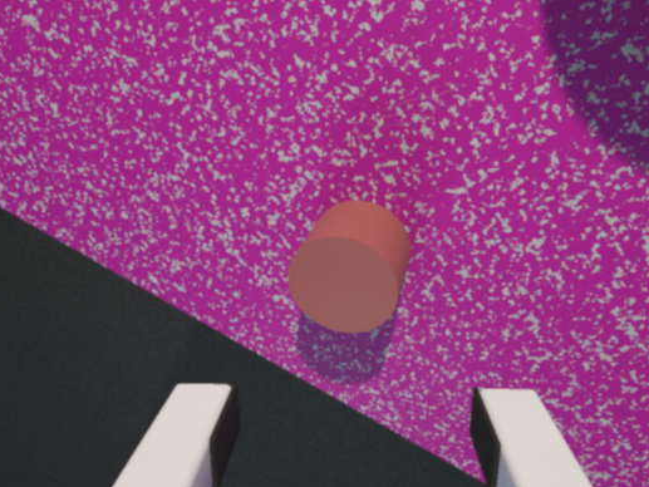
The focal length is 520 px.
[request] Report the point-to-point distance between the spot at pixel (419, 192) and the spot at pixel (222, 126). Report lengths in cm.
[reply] 6.4 cm
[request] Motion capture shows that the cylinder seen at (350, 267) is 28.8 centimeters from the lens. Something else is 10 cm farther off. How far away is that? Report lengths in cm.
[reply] 38.8 cm
